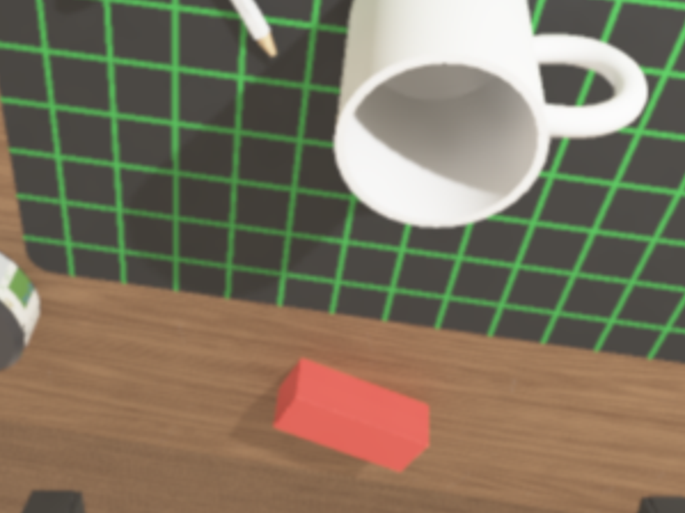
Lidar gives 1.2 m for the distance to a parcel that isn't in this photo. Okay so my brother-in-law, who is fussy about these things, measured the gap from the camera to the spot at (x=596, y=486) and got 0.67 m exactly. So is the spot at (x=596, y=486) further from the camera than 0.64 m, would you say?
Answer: Yes.
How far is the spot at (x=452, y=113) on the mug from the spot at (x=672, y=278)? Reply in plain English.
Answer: In the real scene, the spot at (x=452, y=113) on the mug and the spot at (x=672, y=278) are separated by 0.18 m, point to point.
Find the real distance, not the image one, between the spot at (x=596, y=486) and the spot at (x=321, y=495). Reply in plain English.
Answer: In the real scene, the spot at (x=596, y=486) and the spot at (x=321, y=495) are separated by 2.08 m, point to point.
